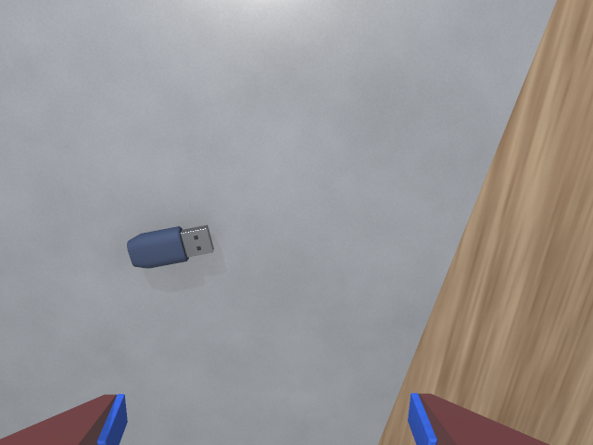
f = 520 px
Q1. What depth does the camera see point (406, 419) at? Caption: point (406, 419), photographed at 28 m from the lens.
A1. I think there's been a mix-up: it looks like 28.2 centimetres, not 28 m.

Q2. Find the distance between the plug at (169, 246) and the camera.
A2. About 22.7 centimetres

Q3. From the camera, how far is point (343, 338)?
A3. About 26.1 centimetres

